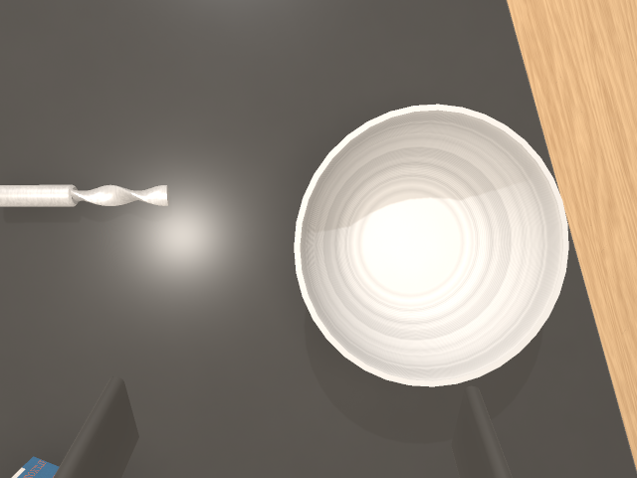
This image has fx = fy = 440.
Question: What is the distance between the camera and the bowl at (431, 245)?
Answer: 270 mm

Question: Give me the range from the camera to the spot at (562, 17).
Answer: 1107 mm

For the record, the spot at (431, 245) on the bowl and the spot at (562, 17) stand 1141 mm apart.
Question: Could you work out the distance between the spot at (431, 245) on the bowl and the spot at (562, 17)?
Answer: 1141 mm

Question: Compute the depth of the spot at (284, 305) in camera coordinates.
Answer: 267 mm

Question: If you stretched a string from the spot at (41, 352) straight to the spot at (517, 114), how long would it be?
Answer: 316 mm

